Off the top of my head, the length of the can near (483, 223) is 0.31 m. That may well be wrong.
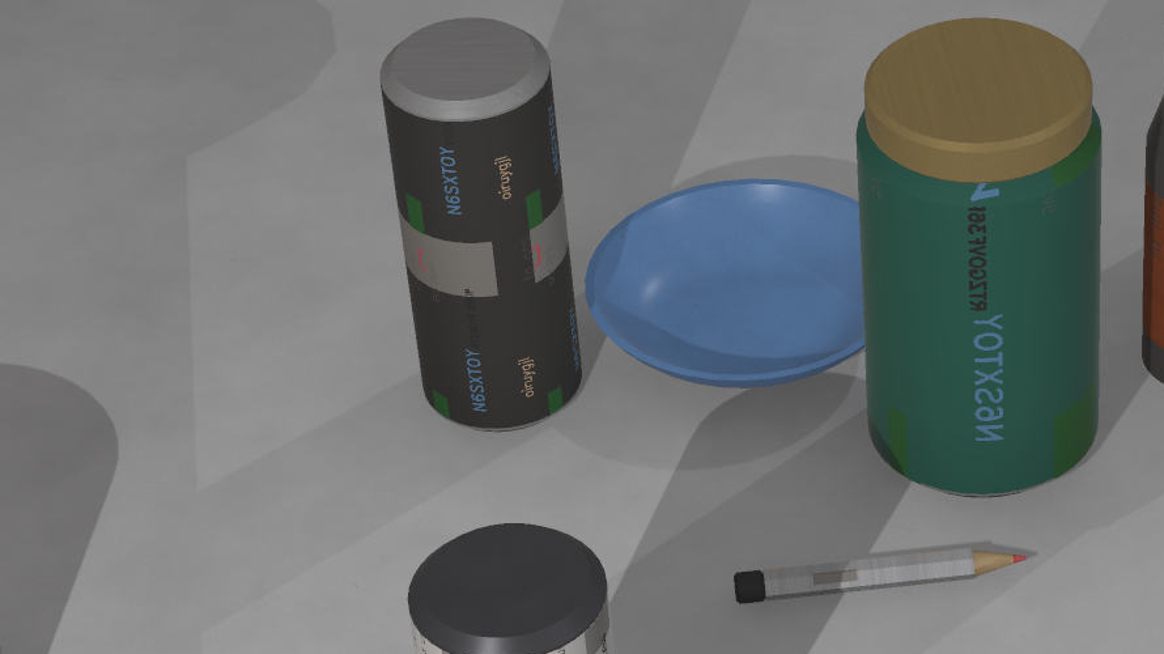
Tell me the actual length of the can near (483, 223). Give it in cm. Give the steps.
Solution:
Distance ≈ 124.7 cm
Endpoints: (459, 18), (502, 430)
Size in the image = √((502 − 459)² + (430 − 18)²) = 414 px
Focal length ≈ 3880 px
Real size = distance × size in the image ÷ focal length = 124.7 × 414 ÷ 3880 = 13.3 cm
